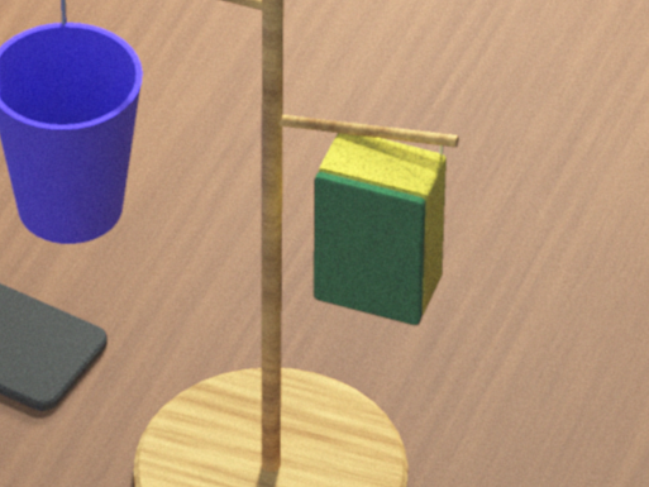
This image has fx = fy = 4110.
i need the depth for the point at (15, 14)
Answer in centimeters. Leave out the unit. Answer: 258
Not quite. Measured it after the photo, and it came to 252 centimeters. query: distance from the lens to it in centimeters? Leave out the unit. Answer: 252
